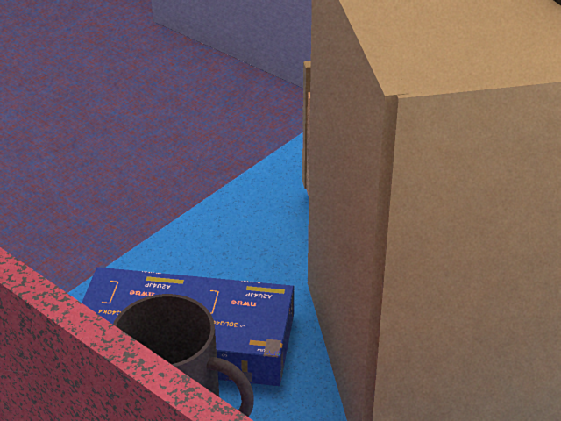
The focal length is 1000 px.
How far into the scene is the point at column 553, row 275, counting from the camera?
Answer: Approx. 70 cm
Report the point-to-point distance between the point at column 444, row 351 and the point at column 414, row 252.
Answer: Approx. 10.6 cm
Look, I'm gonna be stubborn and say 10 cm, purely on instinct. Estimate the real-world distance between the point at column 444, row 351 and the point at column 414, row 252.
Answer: Approx. 10.6 cm
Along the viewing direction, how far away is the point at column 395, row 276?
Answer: Approx. 67.4 cm
